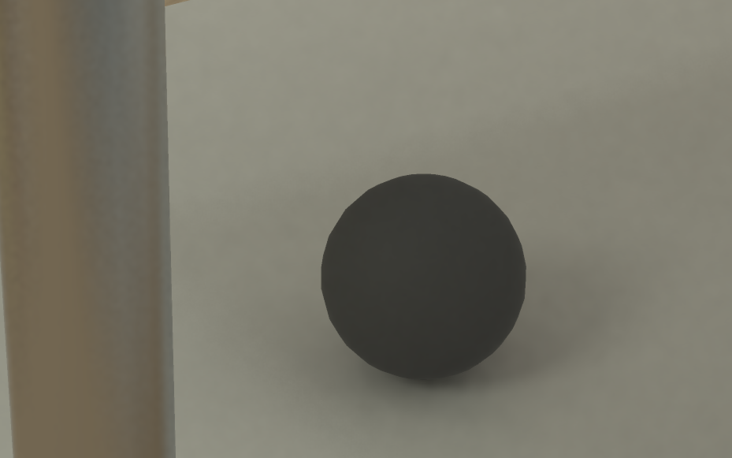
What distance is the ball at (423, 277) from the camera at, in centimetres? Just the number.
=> 45.2
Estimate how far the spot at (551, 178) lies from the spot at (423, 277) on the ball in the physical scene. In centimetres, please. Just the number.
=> 10.3
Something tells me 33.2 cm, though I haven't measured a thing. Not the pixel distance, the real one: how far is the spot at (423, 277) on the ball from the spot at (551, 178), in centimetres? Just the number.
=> 10.3
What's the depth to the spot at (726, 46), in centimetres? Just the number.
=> 60.7
